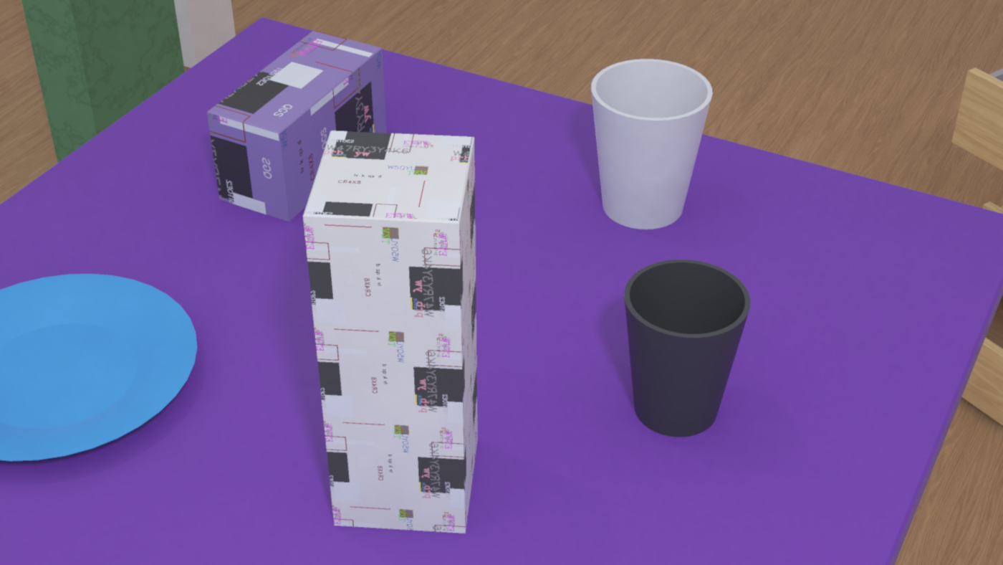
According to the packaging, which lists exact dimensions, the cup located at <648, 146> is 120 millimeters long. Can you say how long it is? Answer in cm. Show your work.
Physical size = 12.0 cm (from the question)
Answer: 12.0 cm
